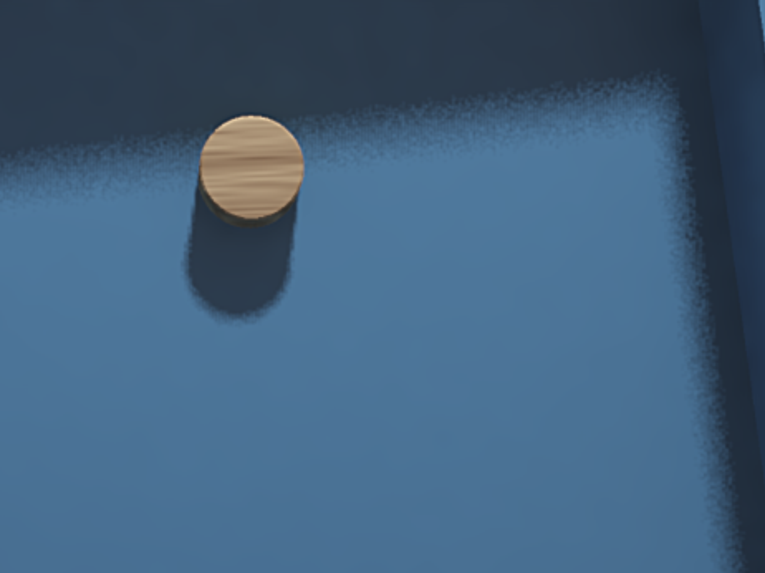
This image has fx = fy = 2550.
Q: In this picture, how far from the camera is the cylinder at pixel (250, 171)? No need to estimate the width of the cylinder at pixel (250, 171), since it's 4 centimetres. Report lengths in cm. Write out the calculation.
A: Physical size ~ 4.0 cm, as given
Endpoints: (199, 172), (303, 172)
Size in the image = 303 - 199 = 104 px
Depth = focal length * physical size / size in the image = 2550 * 4.0 / 104 = 98.1 cm
